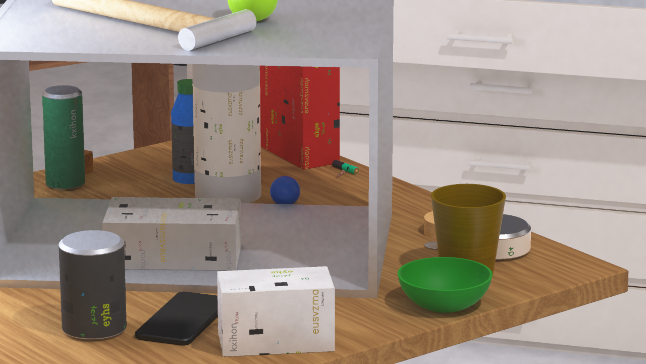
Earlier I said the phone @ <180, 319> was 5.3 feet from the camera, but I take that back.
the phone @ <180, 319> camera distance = 9.4 feet
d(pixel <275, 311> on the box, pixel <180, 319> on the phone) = 0.5 feet
